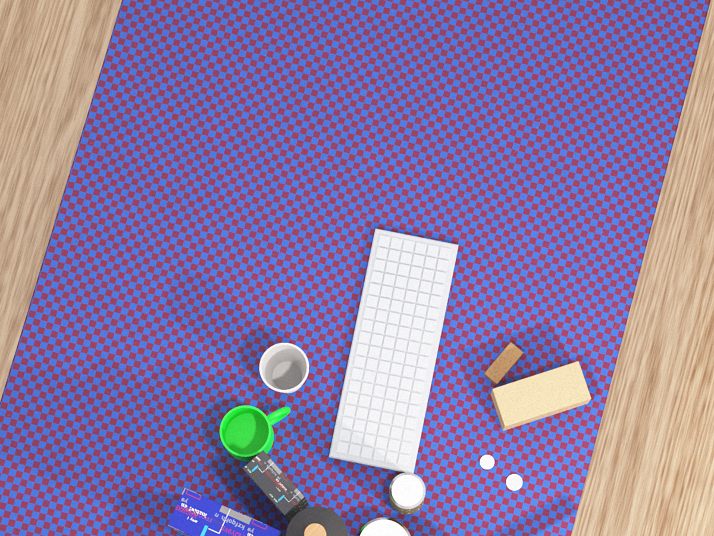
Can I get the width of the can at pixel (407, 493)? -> In reality, the can at pixel (407, 493) is 0.05 metres wide.
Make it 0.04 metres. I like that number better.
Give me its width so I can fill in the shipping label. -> In reality, the can at pixel (407, 493) is 0.05 metres wide.
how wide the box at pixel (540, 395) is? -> The span of the box at pixel (540, 395) from edge to edge is 0.06 metres.
